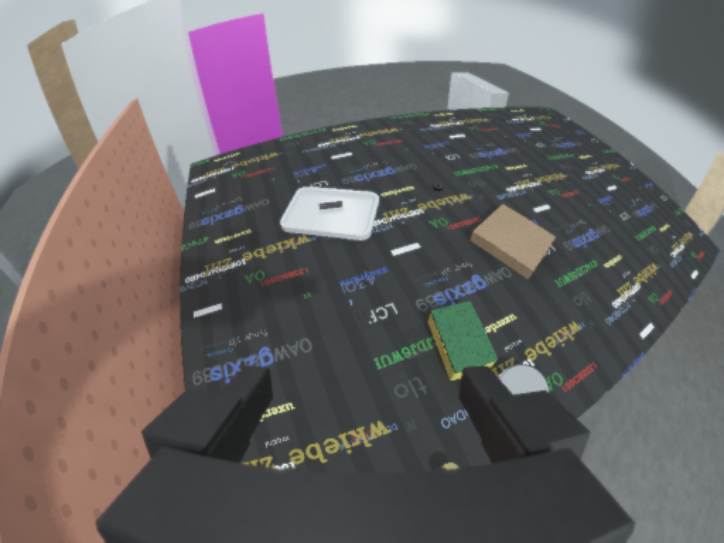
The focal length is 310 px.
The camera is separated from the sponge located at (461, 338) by 42.4 centimetres.
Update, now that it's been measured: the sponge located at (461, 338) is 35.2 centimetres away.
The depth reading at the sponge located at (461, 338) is 35.2 centimetres.
